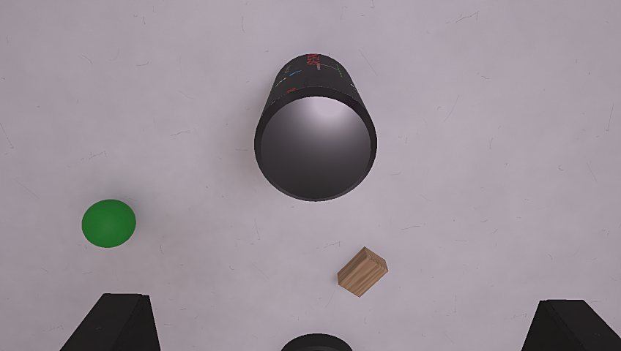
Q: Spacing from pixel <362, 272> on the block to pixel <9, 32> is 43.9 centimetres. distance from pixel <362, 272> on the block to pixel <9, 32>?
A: 43.9 centimetres
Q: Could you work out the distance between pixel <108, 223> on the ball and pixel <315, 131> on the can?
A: Approx. 27.5 centimetres
